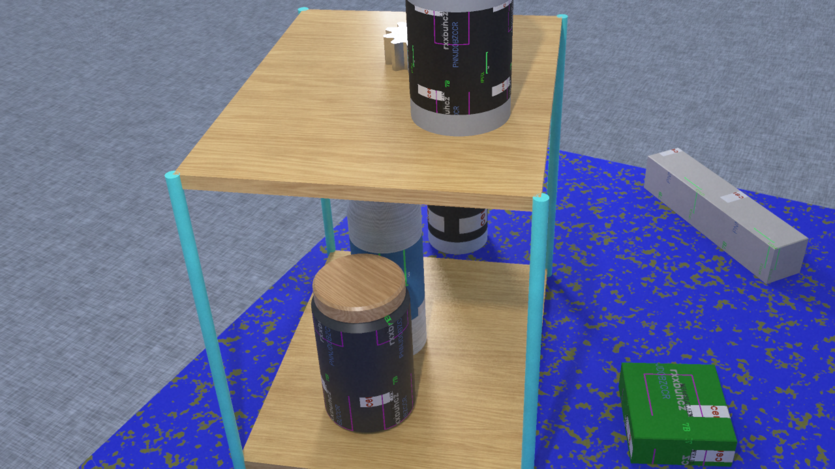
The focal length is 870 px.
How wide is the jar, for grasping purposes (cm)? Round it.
about 7 cm
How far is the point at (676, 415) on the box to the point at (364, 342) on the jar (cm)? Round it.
about 25 cm
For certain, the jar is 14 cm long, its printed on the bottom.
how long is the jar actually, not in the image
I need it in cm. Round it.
14 cm
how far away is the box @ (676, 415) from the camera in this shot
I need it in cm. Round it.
about 67 cm
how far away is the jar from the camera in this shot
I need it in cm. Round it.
about 63 cm
